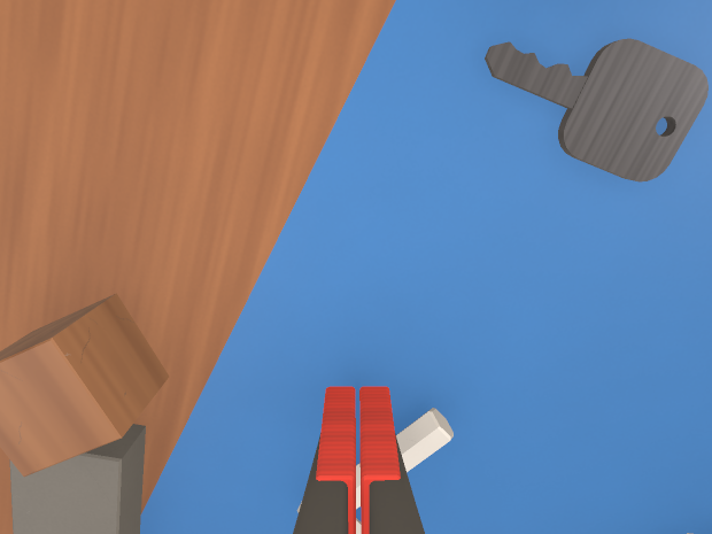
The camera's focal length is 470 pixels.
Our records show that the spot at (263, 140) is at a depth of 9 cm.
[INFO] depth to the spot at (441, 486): 11 cm.
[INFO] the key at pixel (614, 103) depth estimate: 8 cm.
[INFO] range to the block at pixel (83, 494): 10 cm.
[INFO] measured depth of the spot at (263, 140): 9 cm.
